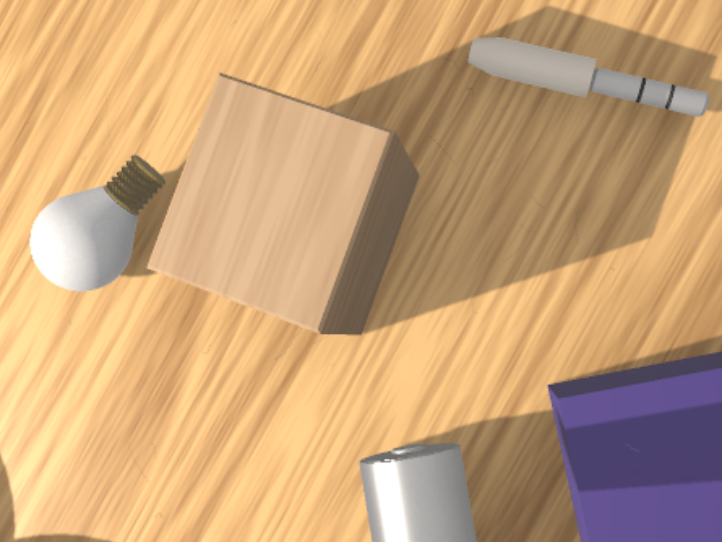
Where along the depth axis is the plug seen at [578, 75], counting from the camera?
The plug seen at [578, 75] sits about 232 mm away.

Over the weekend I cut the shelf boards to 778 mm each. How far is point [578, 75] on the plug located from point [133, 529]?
Roughly 172 mm in a straight line.

